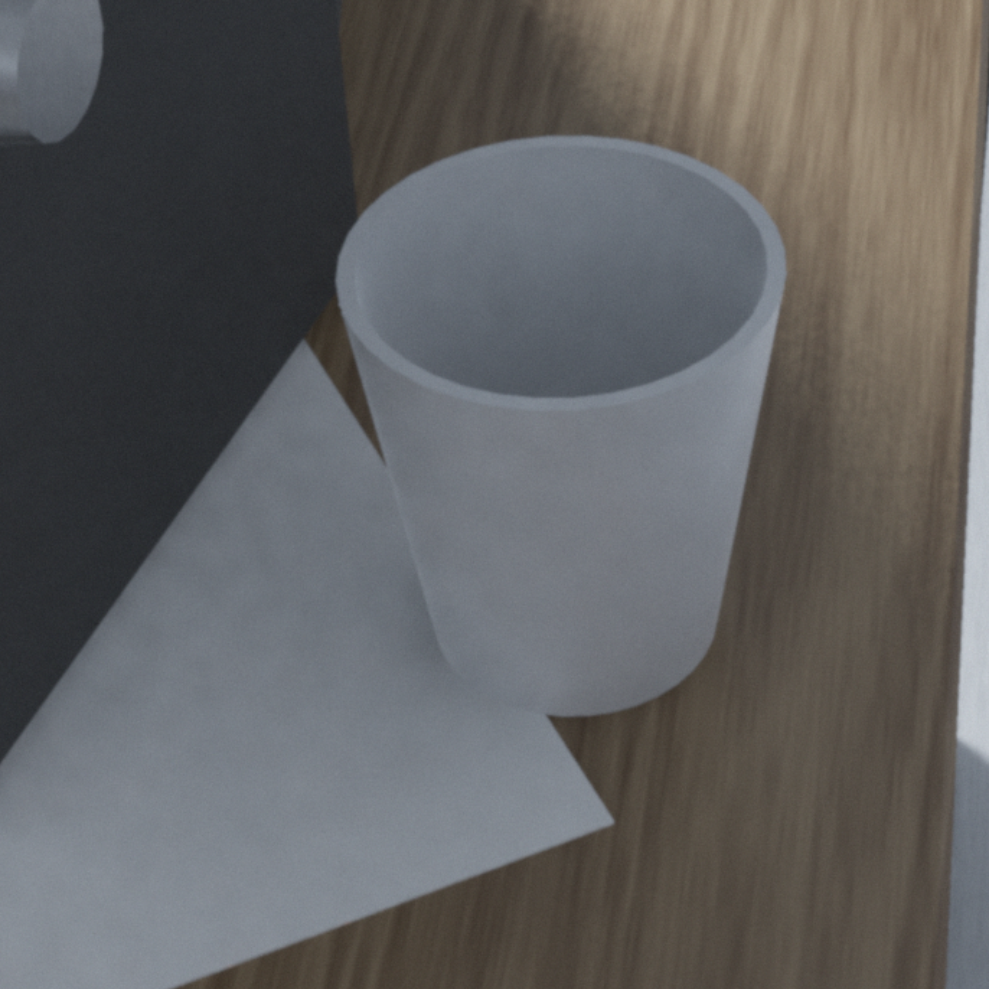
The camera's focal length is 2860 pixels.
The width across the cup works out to 2.6 inches.
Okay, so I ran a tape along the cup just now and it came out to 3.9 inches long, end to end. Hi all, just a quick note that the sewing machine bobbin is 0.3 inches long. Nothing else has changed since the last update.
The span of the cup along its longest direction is 3.9 inches.
